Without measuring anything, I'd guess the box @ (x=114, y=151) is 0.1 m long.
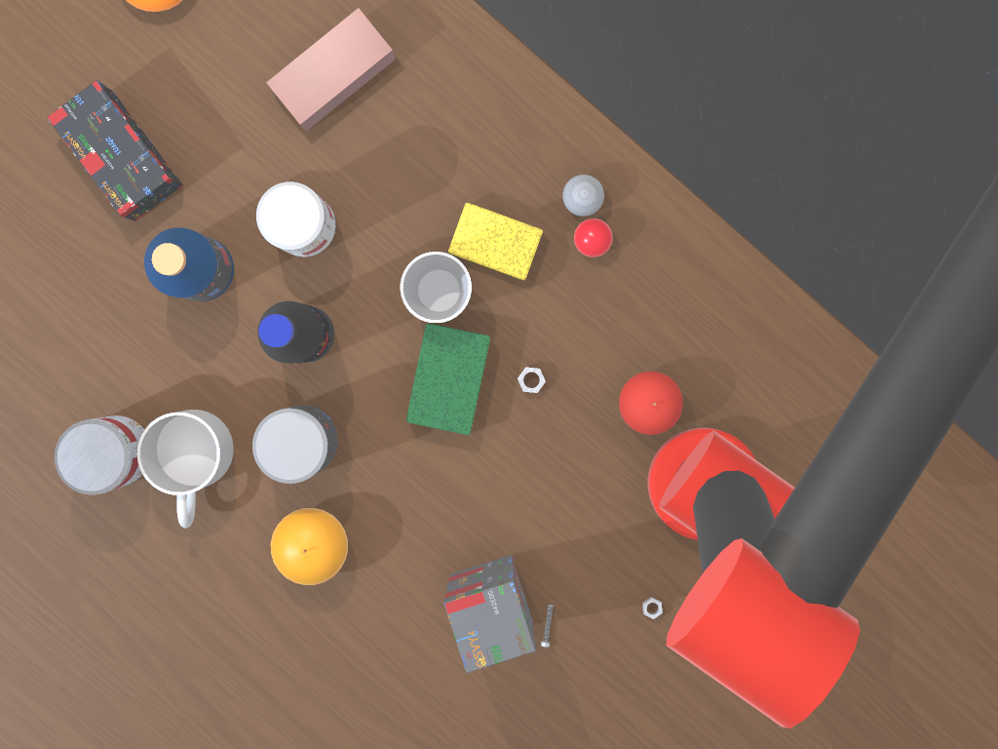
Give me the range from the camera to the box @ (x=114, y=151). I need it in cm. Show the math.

True size ≈ 13.3 cm
Edges: (74, 96), (155, 205)
Size in pixels = √((155 − 74)² + (205 − 96)²) = 136 px
Focal length ≈ 1600 px
Distance from the camera = focal length × true size / size in pixels = 1600 × 13.3 / 136 = 156.5 cm
